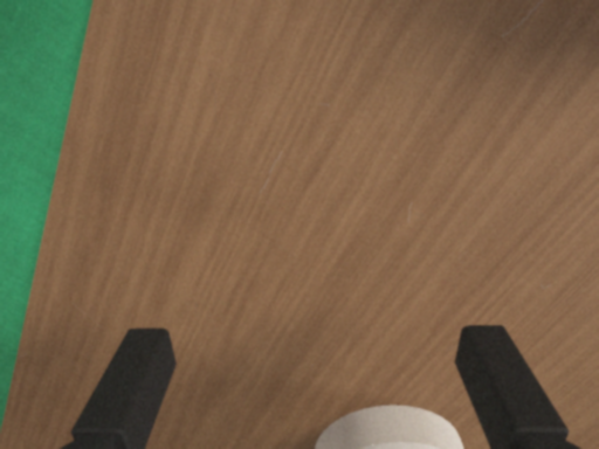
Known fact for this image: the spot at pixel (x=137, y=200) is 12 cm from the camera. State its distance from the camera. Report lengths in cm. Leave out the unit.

12

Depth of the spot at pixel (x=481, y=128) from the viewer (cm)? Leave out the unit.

10.8

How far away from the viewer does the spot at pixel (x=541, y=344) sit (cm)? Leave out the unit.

14.4

